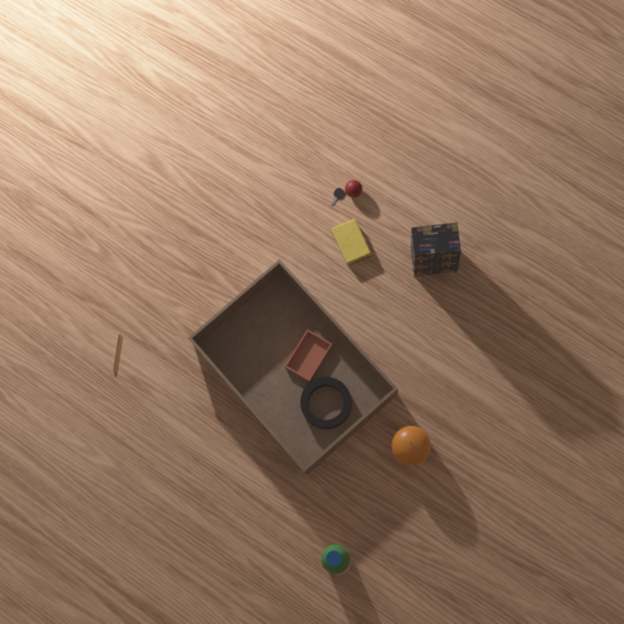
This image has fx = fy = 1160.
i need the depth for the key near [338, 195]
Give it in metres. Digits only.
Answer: 2.6
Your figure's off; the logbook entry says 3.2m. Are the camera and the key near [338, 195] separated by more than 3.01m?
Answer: yes
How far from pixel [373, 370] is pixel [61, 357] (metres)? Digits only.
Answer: 0.85
